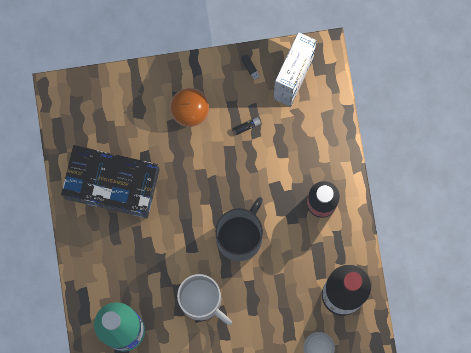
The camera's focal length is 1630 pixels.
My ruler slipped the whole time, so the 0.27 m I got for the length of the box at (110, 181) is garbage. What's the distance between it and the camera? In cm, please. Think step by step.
Real size ≈ 16.2 cm
Edge pixels: (66, 171), (153, 191)
Size in pixels = √((153 − 66)² + (191 − 171)²) = 89 px
Distance from the camera = focal length × real size ÷ size in pixels = 1630 × 16.2 ÷ 89 = 296.7 cm
